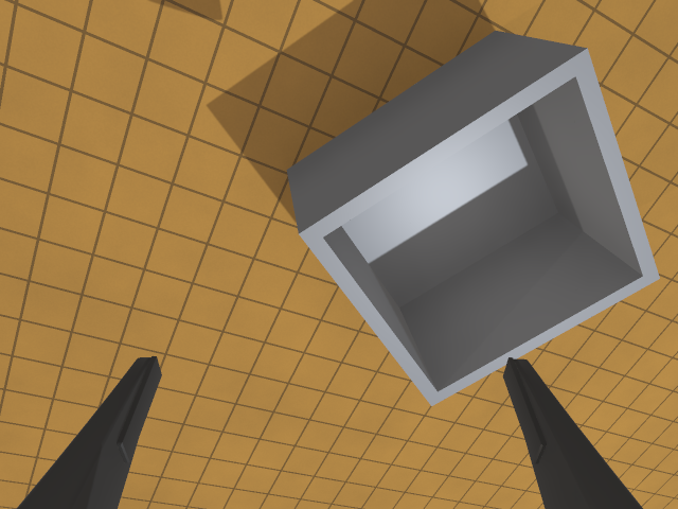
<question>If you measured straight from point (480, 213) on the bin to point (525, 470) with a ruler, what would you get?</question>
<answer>8.7 inches.</answer>
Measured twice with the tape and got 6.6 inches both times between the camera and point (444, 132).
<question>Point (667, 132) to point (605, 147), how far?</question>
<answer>4.3 inches.</answer>
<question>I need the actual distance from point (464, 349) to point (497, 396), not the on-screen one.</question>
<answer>4.6 inches.</answer>
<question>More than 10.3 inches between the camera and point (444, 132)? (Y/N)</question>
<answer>N.</answer>
